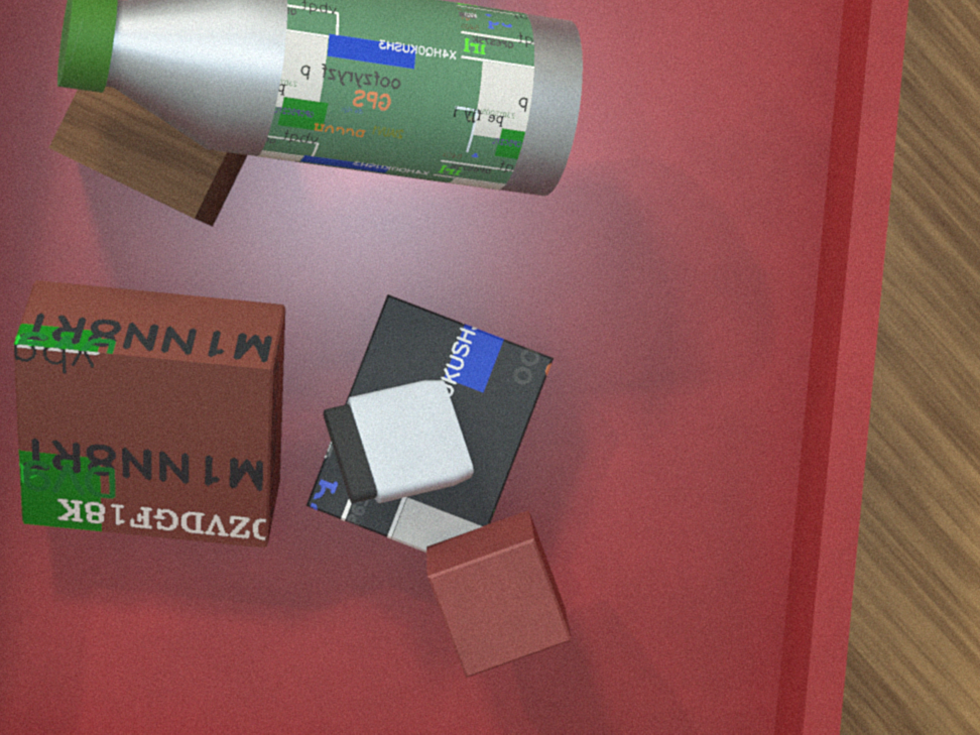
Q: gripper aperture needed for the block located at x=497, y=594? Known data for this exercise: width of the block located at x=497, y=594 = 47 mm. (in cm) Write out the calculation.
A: True size ≈ 4.7 cm, as given
There's nothing to calculate: the width is 4.7 cm.
